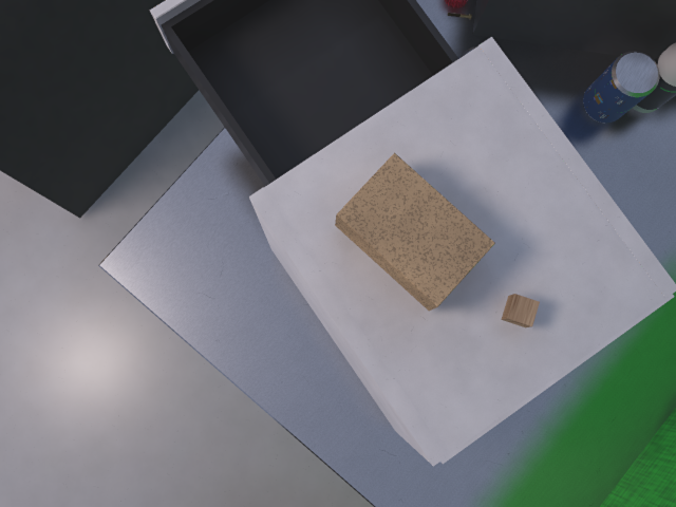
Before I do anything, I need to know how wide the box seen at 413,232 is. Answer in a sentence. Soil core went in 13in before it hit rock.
It measures about 3.4in.
